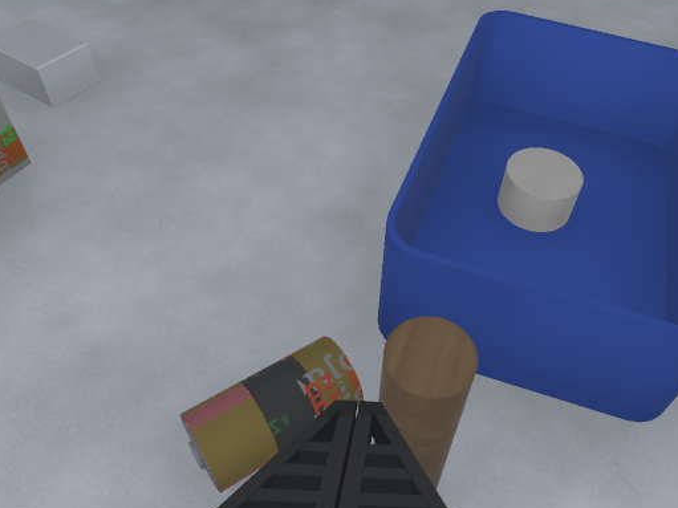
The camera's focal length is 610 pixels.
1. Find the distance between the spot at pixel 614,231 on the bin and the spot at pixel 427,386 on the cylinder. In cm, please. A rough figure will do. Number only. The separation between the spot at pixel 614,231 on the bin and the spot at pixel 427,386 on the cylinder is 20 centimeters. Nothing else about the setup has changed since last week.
20
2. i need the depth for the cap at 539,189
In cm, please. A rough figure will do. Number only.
30
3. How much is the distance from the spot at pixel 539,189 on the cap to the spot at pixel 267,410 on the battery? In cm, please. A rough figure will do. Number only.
17
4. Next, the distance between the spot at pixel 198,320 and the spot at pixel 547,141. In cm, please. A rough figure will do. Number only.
23
